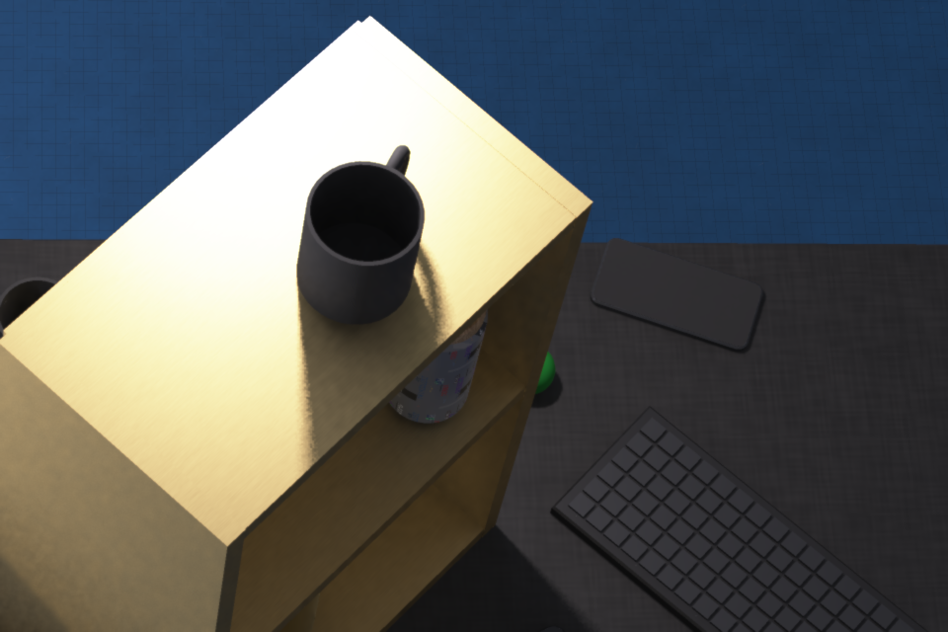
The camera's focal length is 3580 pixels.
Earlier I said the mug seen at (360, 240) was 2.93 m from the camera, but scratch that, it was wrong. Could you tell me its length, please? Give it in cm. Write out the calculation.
Depth ~ 239.4 cm
Opposite edges: (346, 323), (373, 162)
Size in the image = sqrt((373 - 346)**2 + (323 - 162)**2) = 163 px
Physical size = depth * size in the image / focal length = 239.4 * 163 / 3580 = 10.9 cm
